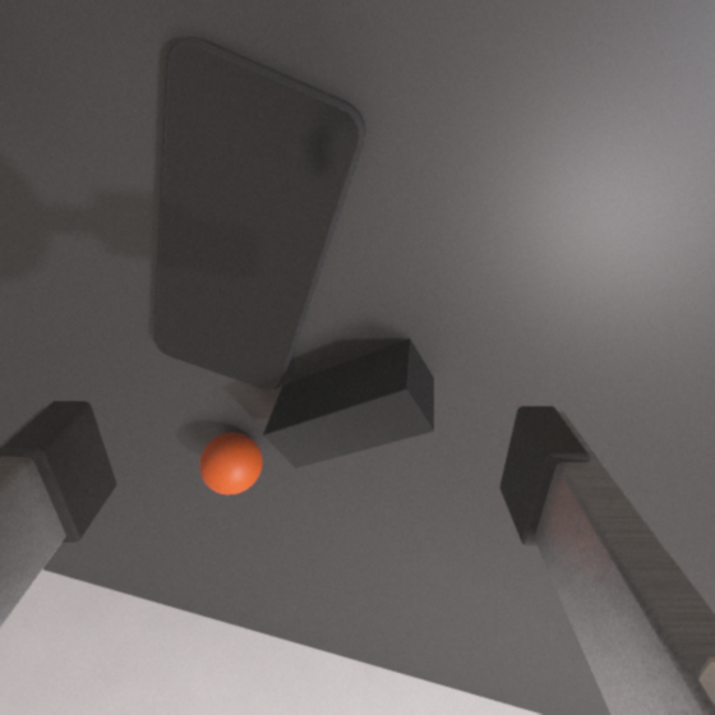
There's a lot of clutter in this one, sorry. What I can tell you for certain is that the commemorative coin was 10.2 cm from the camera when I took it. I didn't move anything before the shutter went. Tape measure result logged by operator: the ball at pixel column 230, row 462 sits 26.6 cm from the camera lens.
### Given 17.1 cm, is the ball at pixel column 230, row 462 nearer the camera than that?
no

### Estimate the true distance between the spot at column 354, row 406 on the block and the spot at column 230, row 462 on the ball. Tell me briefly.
10.6 cm

